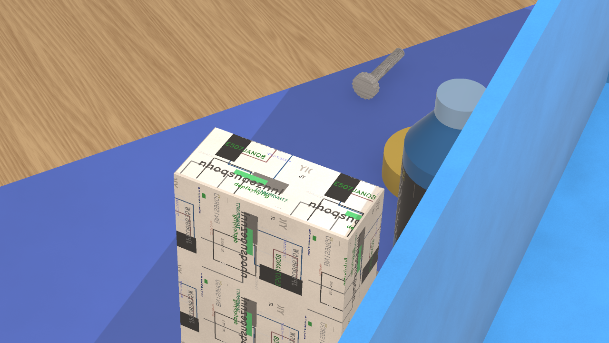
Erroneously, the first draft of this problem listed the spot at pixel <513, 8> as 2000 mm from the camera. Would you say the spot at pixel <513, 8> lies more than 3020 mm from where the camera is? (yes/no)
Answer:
no
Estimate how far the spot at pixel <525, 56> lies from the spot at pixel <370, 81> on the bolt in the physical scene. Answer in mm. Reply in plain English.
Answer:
The Euclidean distance from the spot at pixel <370, 81> on the bolt to the spot at pixel <525, 56> measures 317 mm.
